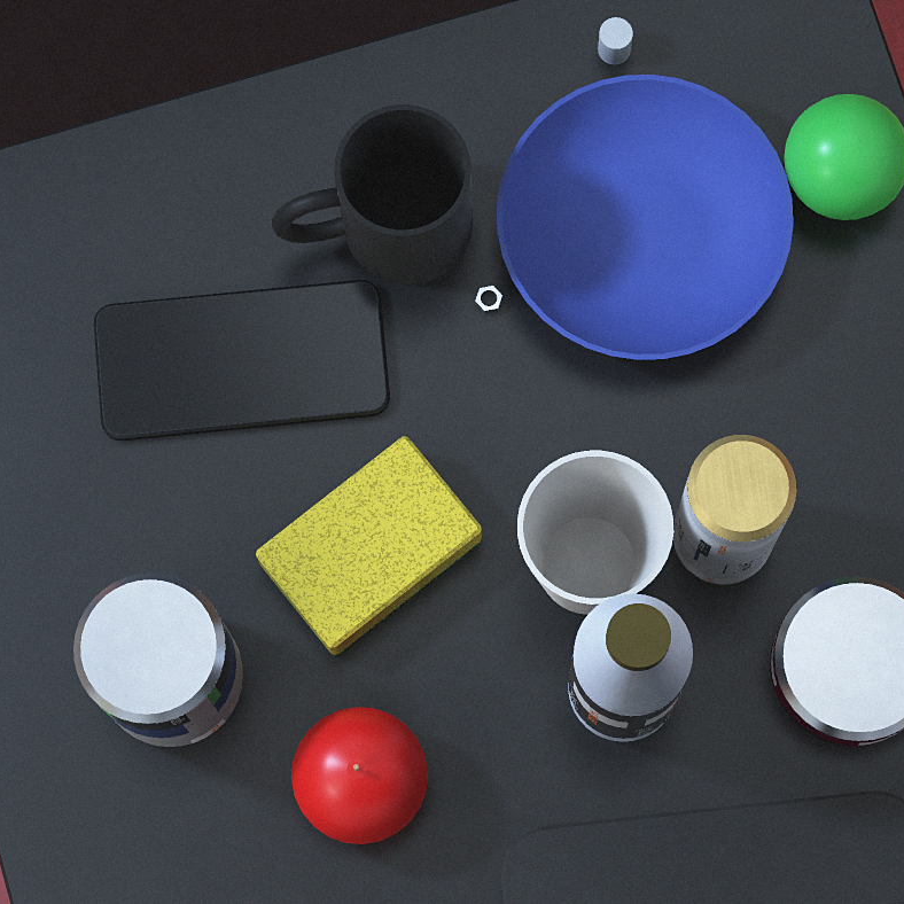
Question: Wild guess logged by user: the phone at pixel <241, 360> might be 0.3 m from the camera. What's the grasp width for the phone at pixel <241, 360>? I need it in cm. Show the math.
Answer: Distance from the camera ≈ 157.9 cm
Edge pixels: (234, 291), (247, 428)
Span in pixels = √((247 - 234)² + (428 - 291)²) = 138 px
Focal length ≈ 2970 px
Actual span = distance from the camera × span in pixels / focal length = 157.9 × 138 / 2970 = 7.3 cm
